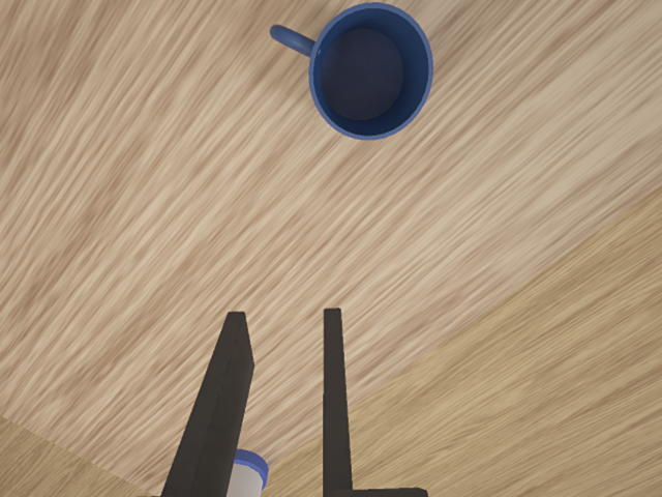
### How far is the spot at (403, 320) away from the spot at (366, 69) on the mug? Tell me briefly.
About 279 mm.

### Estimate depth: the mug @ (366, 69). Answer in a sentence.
The depth is 326 mm.

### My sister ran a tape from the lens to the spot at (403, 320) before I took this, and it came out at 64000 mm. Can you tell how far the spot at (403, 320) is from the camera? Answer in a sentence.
64000 mm can't be right. It looks like about 444 mm.

